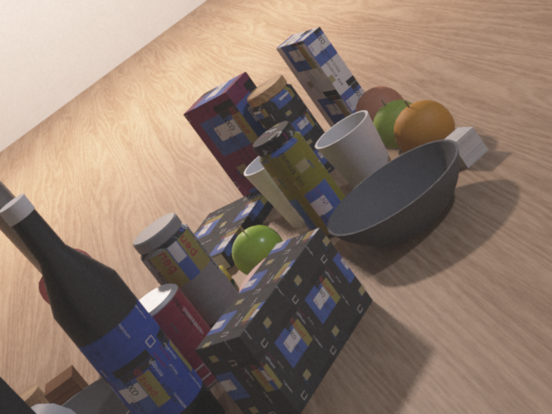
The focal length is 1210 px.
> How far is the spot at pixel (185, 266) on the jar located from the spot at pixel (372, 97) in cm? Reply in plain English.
That's roughly 42.4 cm.
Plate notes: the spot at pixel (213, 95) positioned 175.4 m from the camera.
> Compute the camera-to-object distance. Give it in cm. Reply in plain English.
About 175.4 cm, going by the photo. Is 175.4 m a typo?
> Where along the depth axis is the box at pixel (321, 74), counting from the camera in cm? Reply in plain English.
Roughly 170 cm from the viewpoint.
